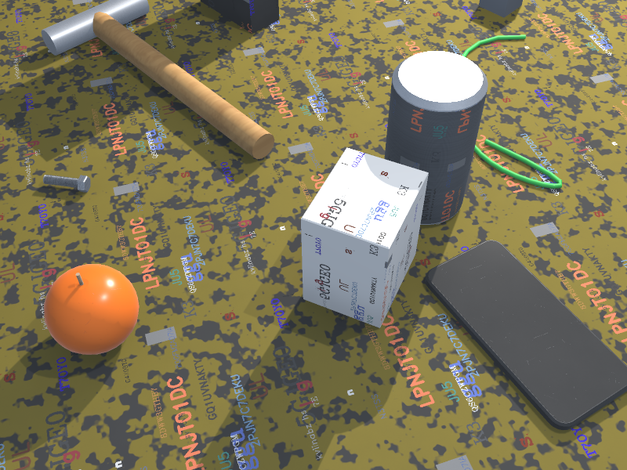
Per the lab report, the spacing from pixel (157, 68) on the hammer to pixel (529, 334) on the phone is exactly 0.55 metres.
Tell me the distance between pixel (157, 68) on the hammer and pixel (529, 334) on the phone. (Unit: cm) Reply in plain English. Based on your figure, 55cm.
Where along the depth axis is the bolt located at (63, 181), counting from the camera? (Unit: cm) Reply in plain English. The depth is 79.5cm.
